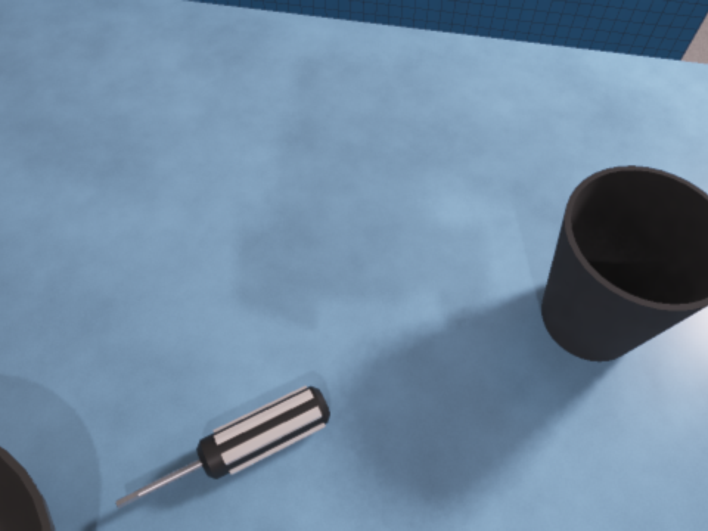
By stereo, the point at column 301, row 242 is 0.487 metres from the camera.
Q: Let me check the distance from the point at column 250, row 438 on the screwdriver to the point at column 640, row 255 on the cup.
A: 0.304 metres
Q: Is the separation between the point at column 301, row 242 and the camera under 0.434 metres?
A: no
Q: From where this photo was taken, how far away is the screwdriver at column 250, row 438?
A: 0.376 metres
